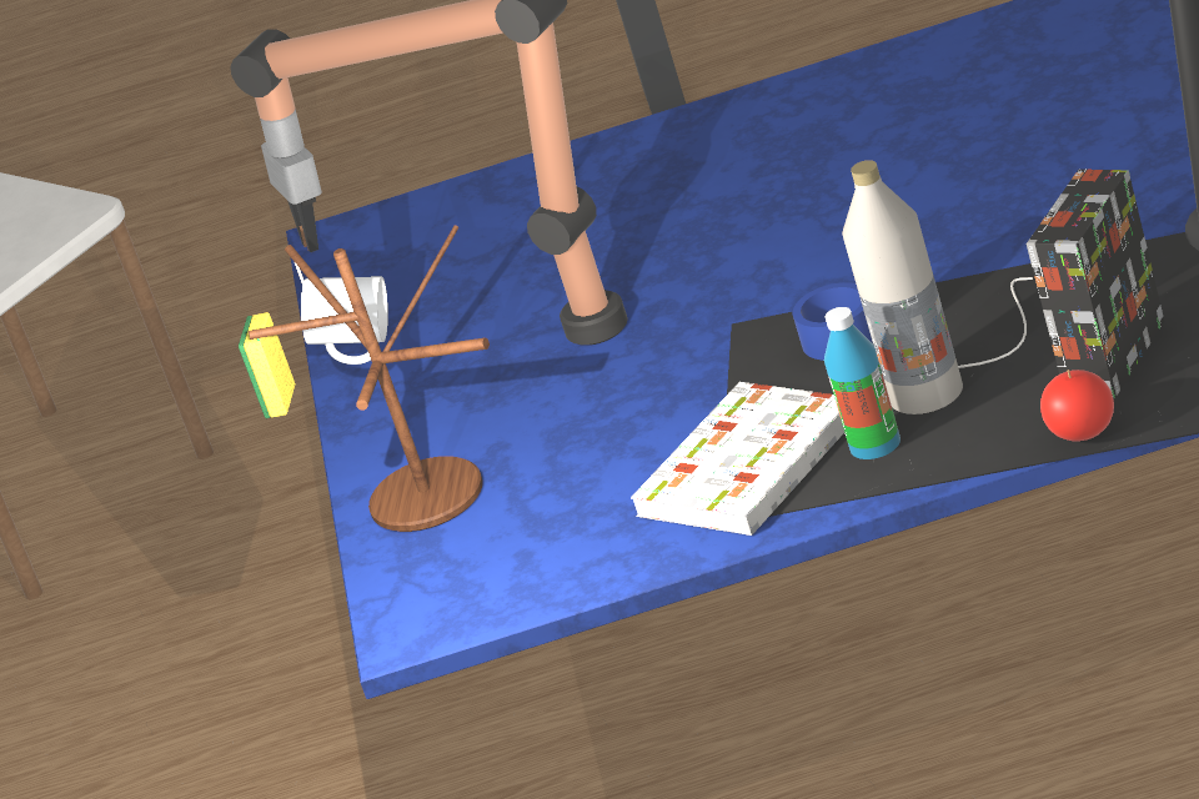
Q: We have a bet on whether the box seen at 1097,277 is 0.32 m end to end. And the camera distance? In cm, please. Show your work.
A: Physical size ≈ 24.5 cm
Endpoints: (1071, 179), (1120, 388)
Size in pixels = sqrt((1120 - 1071)^2 + (388 - 179)^2) = 215 px
Focal length ≈ 4090 px
Distance = focal length * physical size / size in pixels = 4090 * 24.5 / 215 = 466.1 cm
